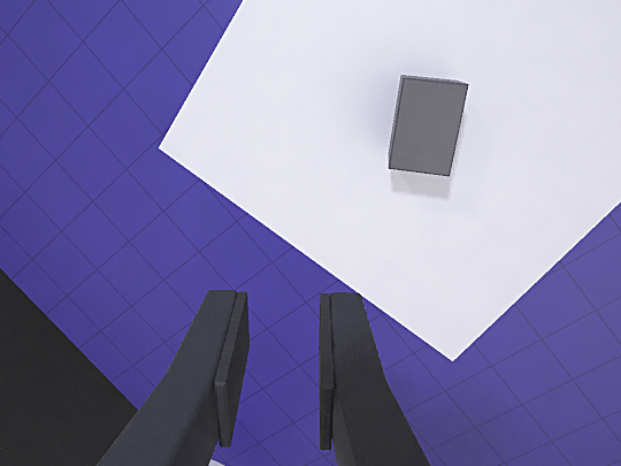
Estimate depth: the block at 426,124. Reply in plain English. The camera is separated from the block at 426,124 by 26.5 cm.
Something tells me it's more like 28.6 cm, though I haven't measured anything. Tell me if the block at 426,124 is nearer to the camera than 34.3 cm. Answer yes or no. Yes
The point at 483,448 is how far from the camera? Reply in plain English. The camera sees the point at 483,448 at a depth of 38.1 cm.
